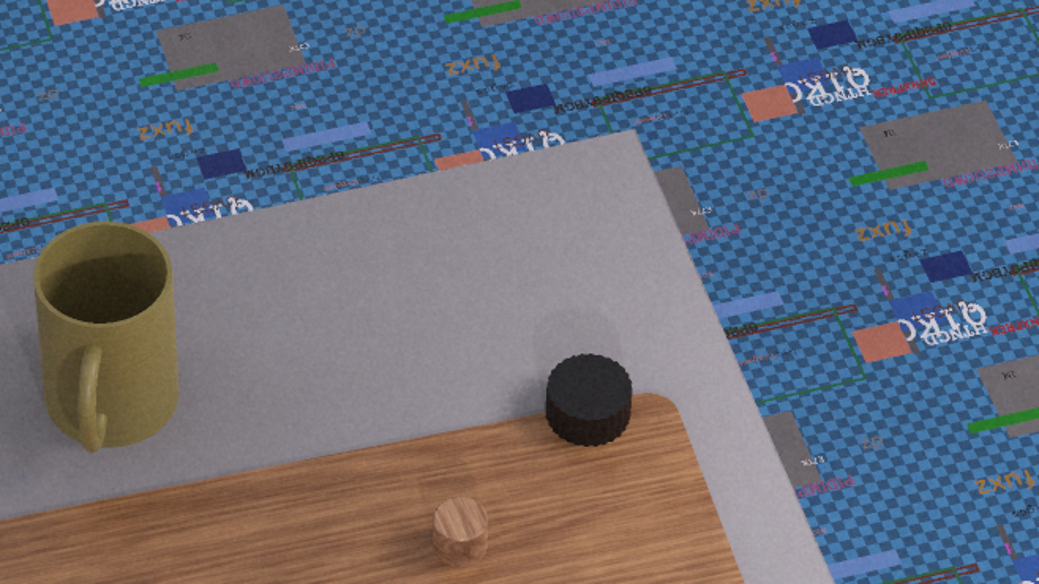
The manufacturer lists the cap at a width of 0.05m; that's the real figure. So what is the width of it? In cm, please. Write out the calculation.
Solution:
Real span ≈ 5.0 cm (given)
There's nothing to calculate: the width is 5.0 cm.
